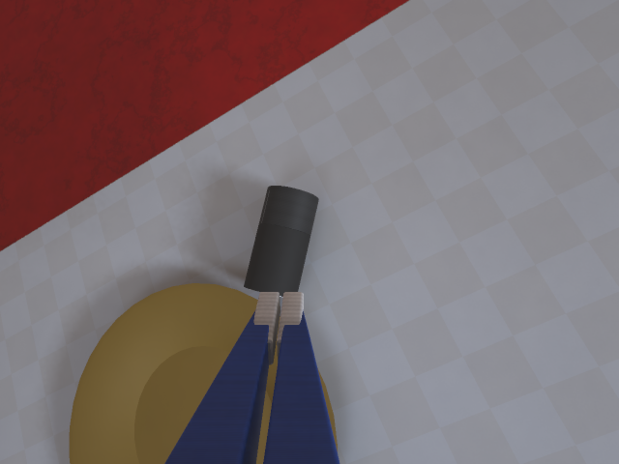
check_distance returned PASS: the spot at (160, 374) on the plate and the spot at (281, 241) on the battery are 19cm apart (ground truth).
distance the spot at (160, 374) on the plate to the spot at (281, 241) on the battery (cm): 19
